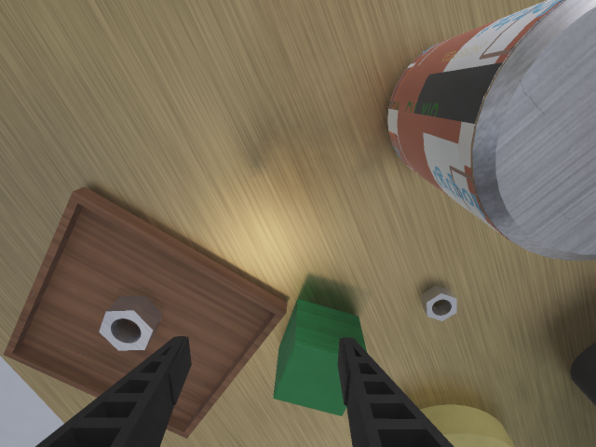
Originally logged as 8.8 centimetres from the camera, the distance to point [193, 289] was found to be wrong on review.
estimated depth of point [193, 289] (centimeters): 22.8
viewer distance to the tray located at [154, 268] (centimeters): 22.3
